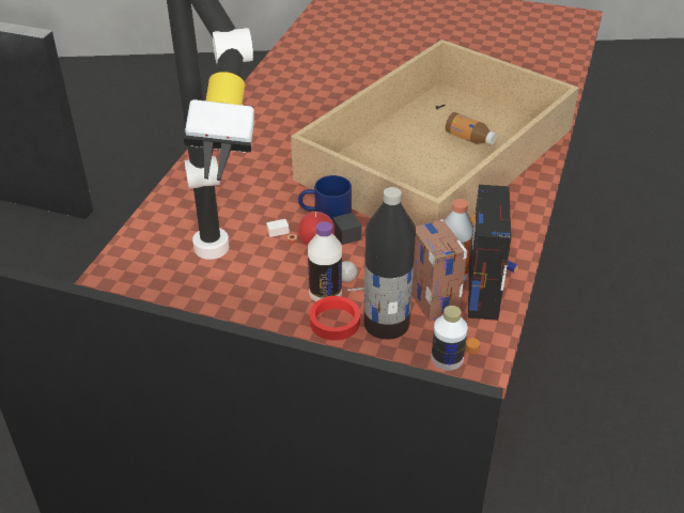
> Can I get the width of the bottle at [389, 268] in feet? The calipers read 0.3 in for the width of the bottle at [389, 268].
That 0.3 in doesn't fit this picture. I'd estimate 0.3 ft.
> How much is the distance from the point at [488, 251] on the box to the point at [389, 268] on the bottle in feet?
0.6 ft
